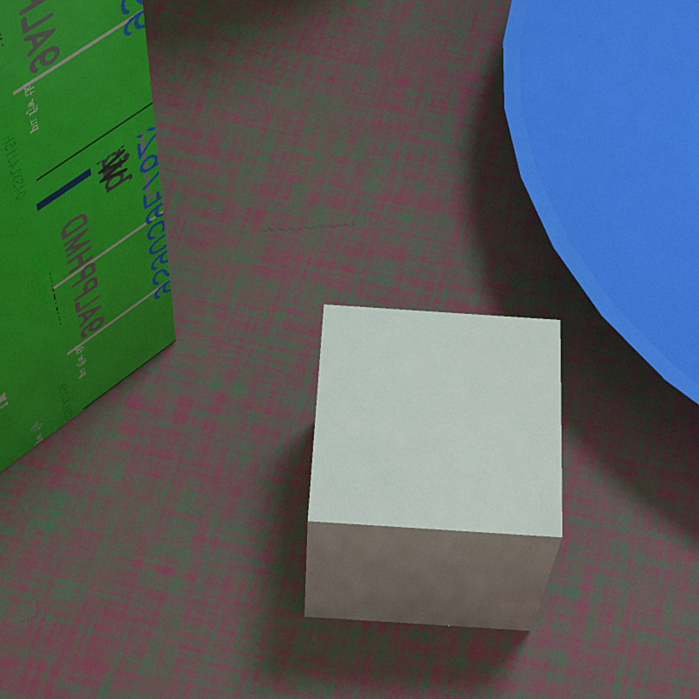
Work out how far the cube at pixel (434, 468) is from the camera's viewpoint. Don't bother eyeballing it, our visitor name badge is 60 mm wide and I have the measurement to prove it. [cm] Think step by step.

Actual size: about 3.7 cm
Edge pixels: (312, 460), (561, 476)
Apparent size = sqrt((561 - 312)^2 + (476 - 460)^2) = 250 px
Focal length: about 1730 px
Depth = focal length * actual size / apparent size = 1730 * 3.7 / 250 = 25.6 cm
